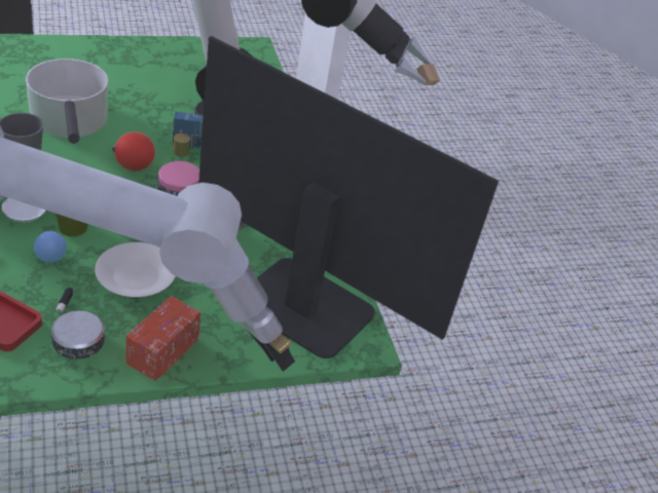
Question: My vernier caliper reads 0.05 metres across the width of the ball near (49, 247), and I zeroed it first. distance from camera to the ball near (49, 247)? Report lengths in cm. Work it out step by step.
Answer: Real size ≈ 5.0 cm (as stated)
Edge pixels: (39, 235), (61, 257)
Size in the image = √((61 − 39)² + (257 − 235)²) = 31 px
Focal length ≈ 890 px
Distance = focal length × real size / size in the image = 890 × 5.0 / 31 = 143.5 cm
